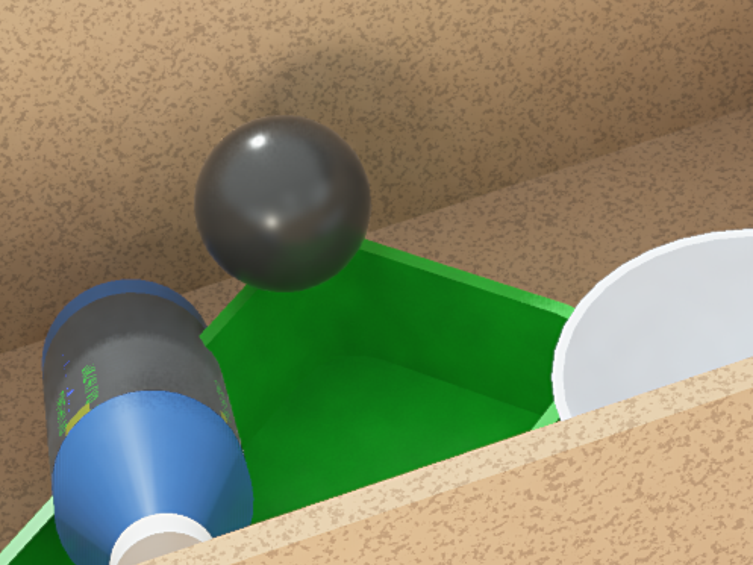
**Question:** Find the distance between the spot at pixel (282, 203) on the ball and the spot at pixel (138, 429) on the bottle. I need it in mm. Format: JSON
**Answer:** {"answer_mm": 103}

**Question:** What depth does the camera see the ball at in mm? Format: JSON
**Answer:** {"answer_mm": 859}

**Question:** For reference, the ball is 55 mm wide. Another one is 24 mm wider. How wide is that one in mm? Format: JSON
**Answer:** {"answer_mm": 79}

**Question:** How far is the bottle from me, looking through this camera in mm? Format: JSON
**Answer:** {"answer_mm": 785}

